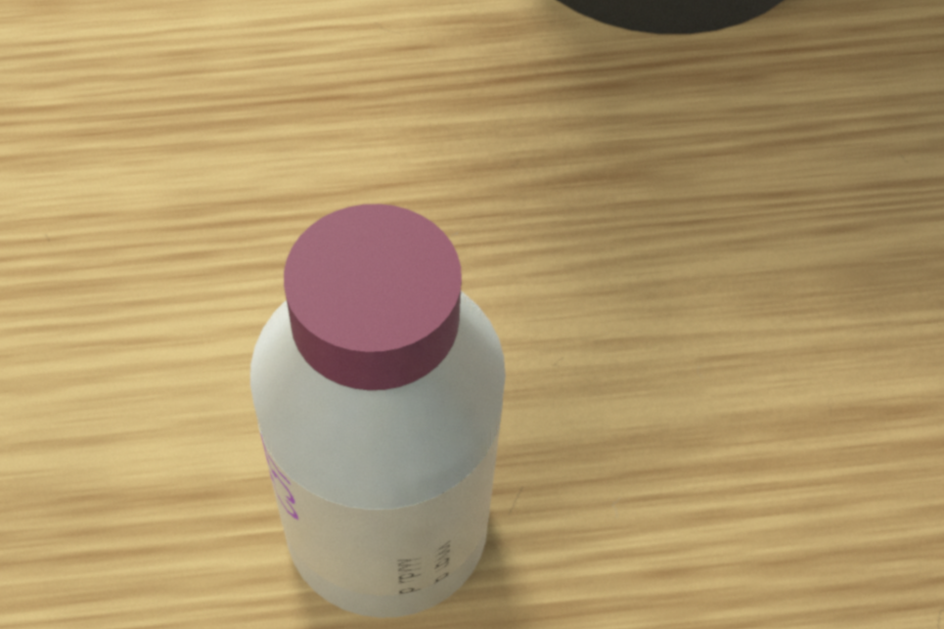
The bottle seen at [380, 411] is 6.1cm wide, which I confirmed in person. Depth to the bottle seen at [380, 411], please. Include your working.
Physical span = 6.1 cm (your figure)
Edge pixels: (253, 396), (499, 423)
Apparent span = √((499 - 253)² + (423 - 396)²) = 247 px
Focal length ≈ 1260 px
Distance = focal length · physical span / apparent span = 1260 · 6.1 / 247 = 31.1 cm
